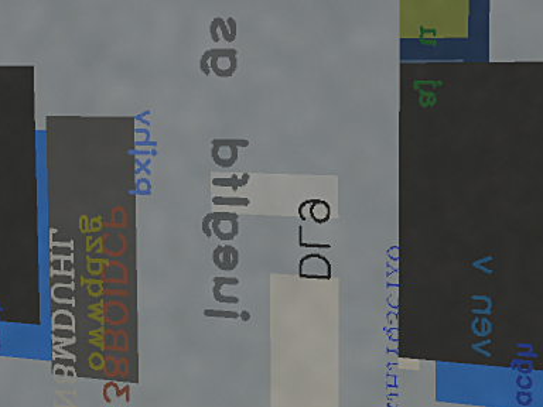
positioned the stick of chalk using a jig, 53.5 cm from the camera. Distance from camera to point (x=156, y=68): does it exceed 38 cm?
No.
